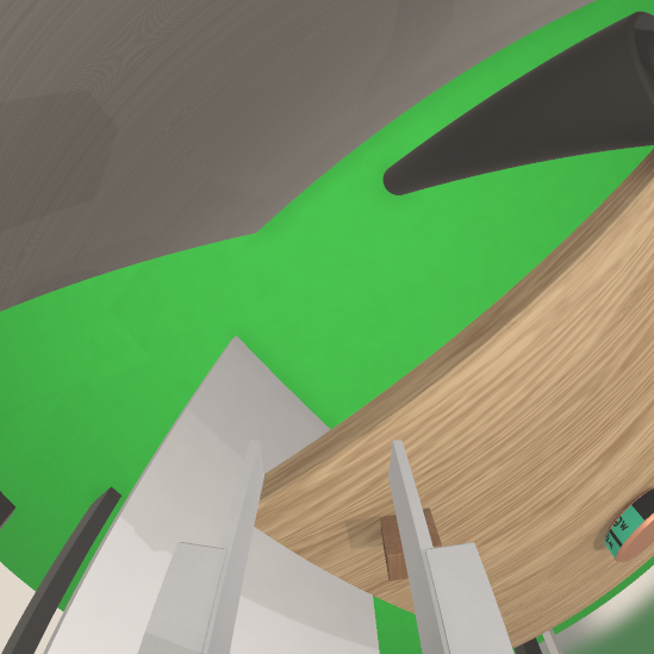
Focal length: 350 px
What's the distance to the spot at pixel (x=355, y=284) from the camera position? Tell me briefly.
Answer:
About 1.005 m.
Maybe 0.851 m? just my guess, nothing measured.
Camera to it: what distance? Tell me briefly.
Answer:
1.005 m, roughly.
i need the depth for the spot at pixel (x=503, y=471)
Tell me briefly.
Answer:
0.188 m from the camera.
